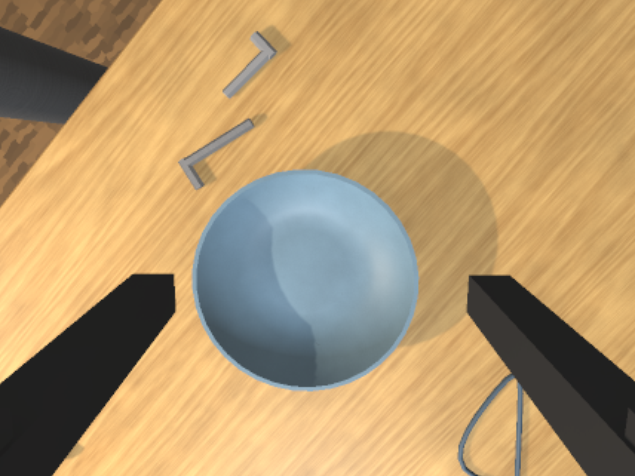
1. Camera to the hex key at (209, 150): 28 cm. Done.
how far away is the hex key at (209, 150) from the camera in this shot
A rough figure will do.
The depth is 28 cm.
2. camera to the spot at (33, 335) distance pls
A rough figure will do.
The camera is 31 cm from the spot at (33, 335).
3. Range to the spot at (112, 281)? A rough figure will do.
Depth: 30 cm.
